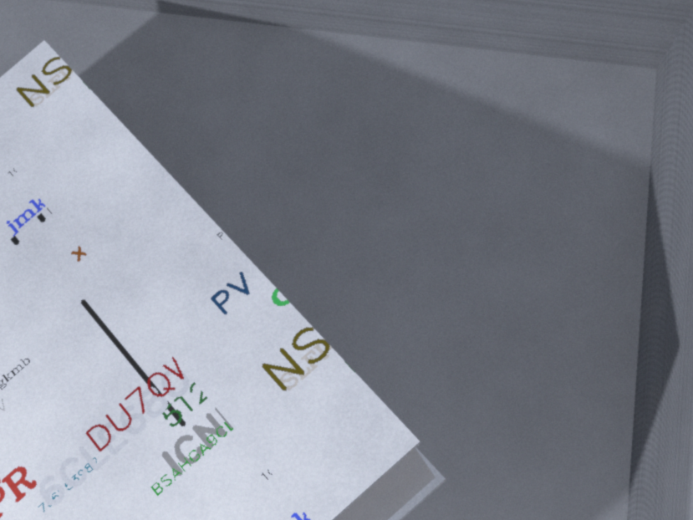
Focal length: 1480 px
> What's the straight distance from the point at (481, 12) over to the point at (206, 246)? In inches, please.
About 4.8 in, straight-line.
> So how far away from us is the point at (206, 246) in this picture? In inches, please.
14.8 in from the camera.
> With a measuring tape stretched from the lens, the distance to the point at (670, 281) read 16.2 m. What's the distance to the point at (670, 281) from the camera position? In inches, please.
I think there's been a mix-up: it looks like 16.2 in, not 16.2 m.
